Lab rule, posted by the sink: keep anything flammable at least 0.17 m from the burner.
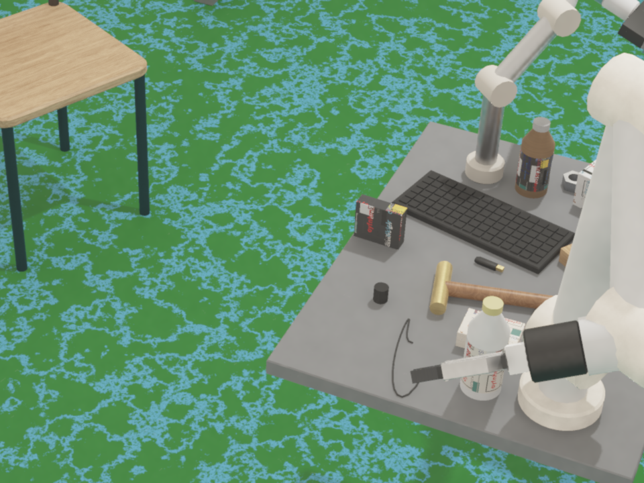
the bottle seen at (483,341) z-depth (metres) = 2.1
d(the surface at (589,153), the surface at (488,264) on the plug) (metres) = 1.8
